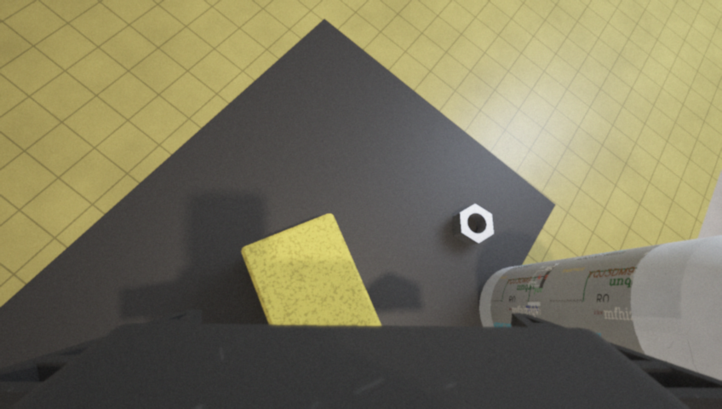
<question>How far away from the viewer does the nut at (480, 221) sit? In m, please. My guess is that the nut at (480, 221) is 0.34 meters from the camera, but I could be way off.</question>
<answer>Somewhere near 0.271 meters.</answer>
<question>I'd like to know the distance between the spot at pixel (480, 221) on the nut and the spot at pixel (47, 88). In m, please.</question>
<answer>It's about 0.32 meters.</answer>
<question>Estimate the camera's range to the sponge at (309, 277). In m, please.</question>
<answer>Depth: 0.203 meters.</answer>
